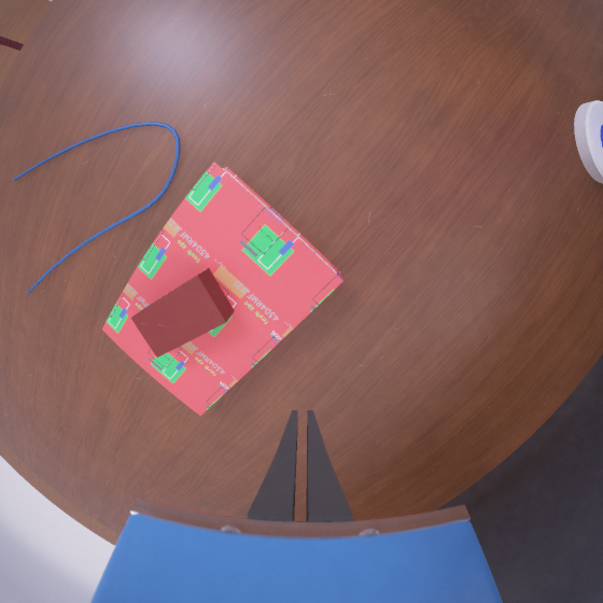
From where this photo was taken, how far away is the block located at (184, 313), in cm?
19.3
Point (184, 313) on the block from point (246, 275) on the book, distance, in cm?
5.1
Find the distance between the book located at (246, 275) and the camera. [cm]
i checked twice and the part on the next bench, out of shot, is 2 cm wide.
20.5
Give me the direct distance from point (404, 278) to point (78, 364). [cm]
36.7
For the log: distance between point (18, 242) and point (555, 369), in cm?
65.3
